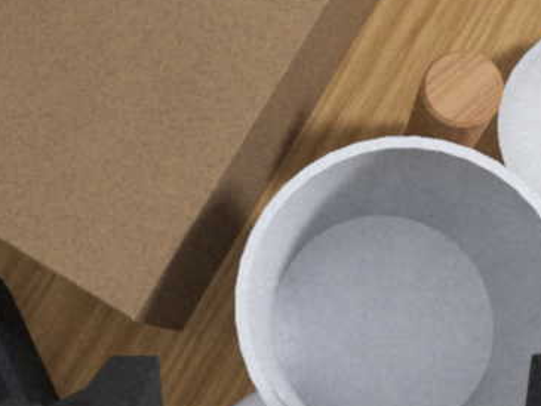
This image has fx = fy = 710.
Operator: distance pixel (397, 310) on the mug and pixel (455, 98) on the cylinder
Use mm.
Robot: 90
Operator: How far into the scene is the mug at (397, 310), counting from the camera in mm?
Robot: 270
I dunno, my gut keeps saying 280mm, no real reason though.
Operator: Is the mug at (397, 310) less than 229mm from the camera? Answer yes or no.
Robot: No.
